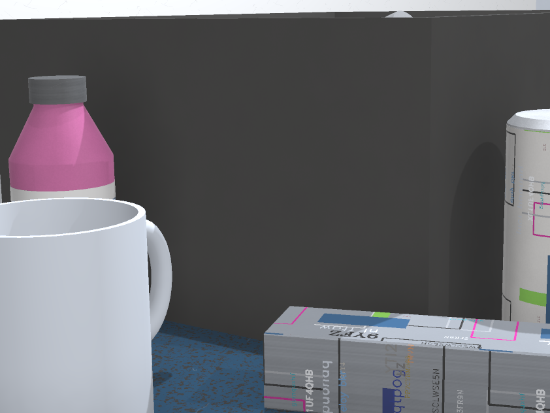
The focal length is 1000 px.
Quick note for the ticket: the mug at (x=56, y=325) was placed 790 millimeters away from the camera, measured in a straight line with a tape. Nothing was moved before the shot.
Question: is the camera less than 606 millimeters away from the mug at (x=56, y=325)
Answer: No.

